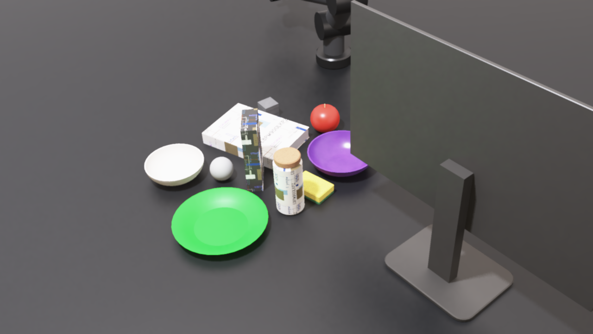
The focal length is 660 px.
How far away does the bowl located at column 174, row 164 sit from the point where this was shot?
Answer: 1642 mm
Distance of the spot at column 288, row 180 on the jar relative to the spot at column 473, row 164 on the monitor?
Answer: 429 mm
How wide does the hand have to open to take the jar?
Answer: 63 mm
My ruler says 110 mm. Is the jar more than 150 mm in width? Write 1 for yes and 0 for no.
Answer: 0
